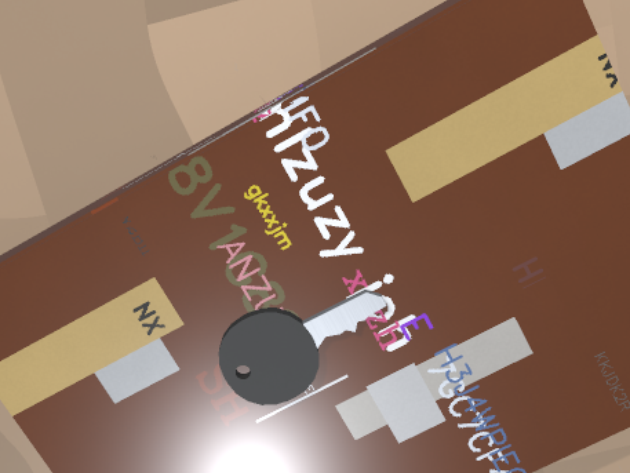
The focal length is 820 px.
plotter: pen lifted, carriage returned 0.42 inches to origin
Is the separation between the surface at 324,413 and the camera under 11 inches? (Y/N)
Y

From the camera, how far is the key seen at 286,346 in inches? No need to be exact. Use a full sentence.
The key seen at 286,346 is at a depth of 8 inches.

